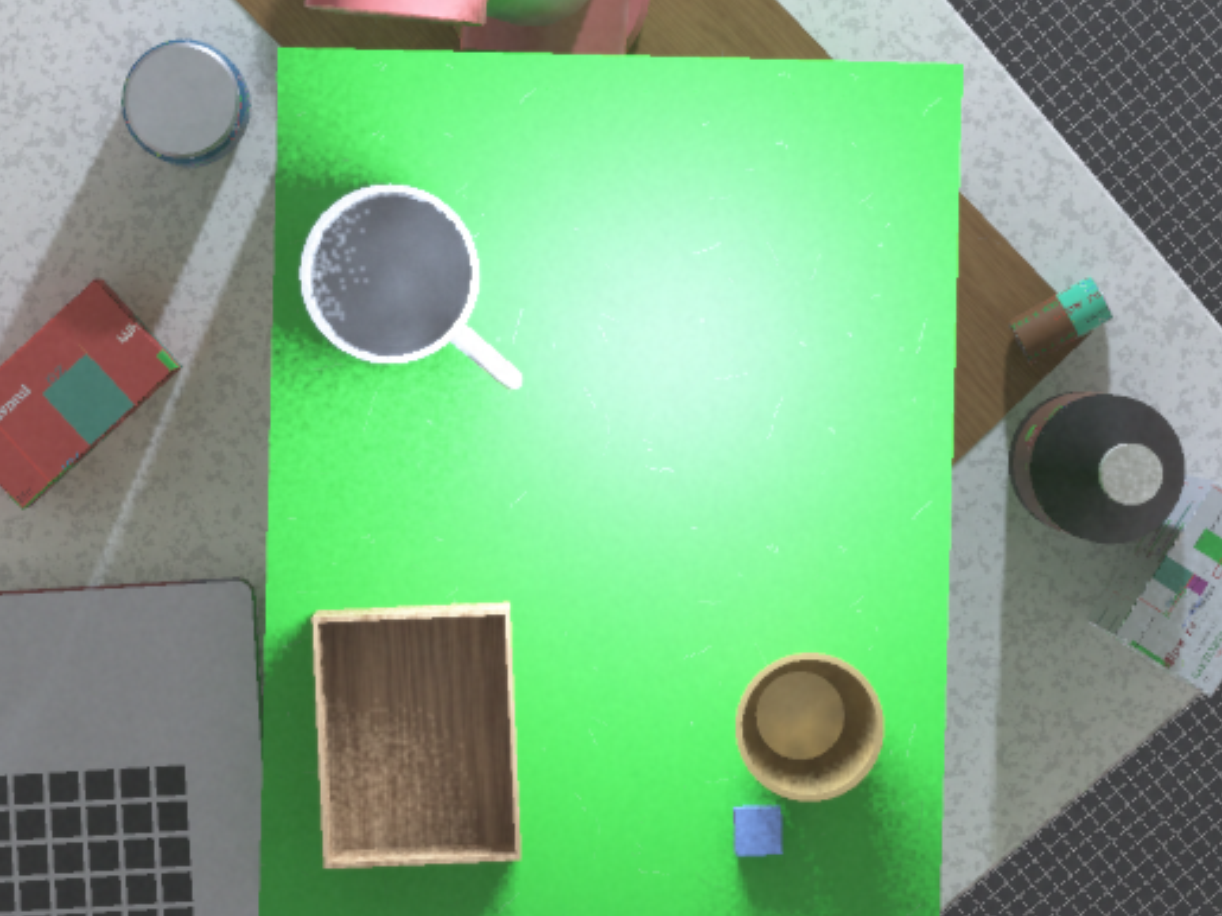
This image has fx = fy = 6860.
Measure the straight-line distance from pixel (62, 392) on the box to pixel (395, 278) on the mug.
1.7 feet

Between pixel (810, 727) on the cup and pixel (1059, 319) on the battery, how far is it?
1.9 feet

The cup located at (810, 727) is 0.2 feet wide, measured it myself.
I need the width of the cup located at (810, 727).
0.2 feet

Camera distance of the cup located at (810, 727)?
9.5 feet

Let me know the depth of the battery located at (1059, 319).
11.1 feet

